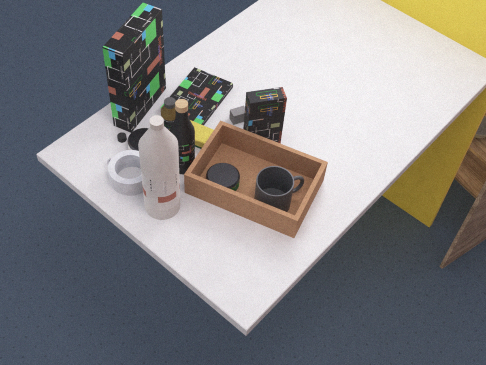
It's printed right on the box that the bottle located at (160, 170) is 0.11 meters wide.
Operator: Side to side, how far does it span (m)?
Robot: 0.11 meters
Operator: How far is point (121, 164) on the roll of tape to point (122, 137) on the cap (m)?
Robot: 0.12 meters
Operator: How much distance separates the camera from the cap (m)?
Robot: 2.34 meters
